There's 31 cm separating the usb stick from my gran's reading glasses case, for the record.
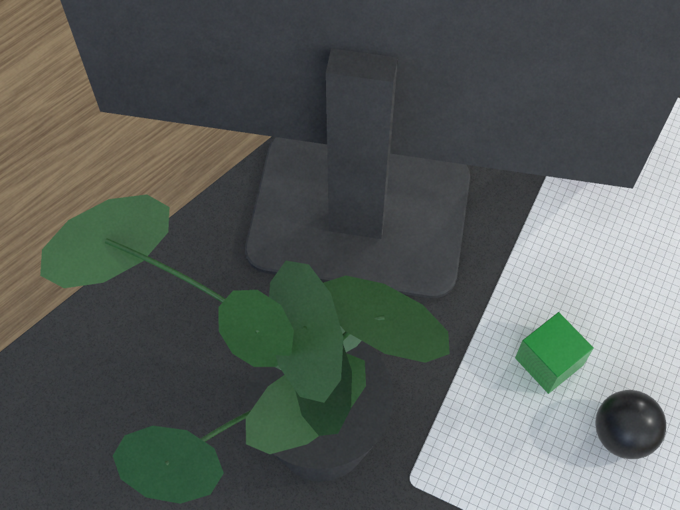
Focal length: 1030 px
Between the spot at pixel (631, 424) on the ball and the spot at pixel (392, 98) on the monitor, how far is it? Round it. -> 36 cm
